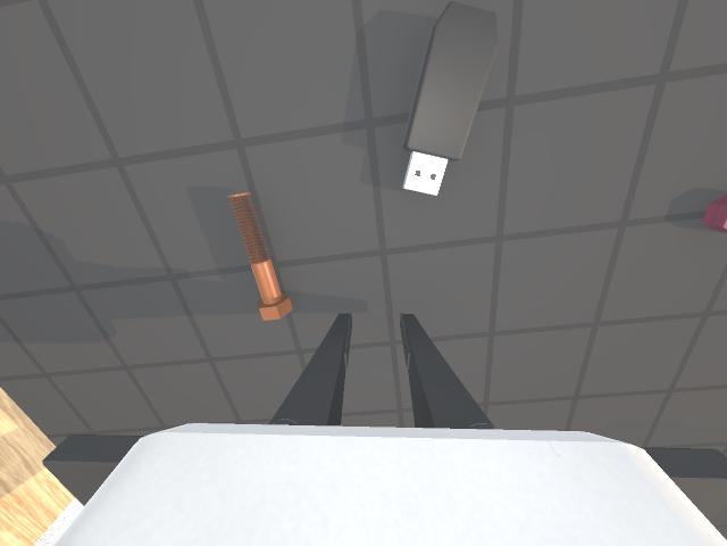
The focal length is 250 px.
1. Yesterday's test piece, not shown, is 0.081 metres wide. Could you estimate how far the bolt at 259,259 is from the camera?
0.097 metres
